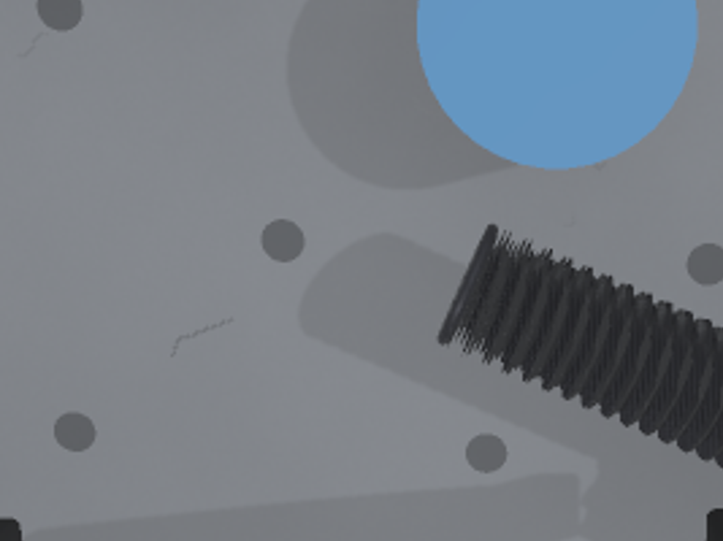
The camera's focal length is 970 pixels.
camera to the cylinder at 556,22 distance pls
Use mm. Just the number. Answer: 102
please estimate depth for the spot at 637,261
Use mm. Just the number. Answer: 127
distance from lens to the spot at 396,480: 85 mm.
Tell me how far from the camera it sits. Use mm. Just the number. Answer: 85
